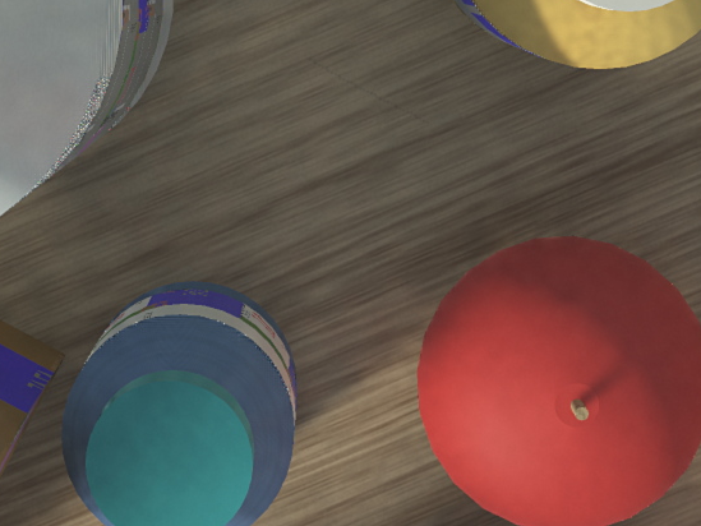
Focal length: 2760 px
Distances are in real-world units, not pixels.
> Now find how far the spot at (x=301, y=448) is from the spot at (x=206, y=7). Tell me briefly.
Looks like 9.7cm.
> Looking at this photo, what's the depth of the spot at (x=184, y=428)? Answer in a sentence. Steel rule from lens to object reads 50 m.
It looks closer to 49.5cm, so I'd double-check that 50 m.
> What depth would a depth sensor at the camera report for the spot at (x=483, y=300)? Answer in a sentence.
I'd say 54.5cm.
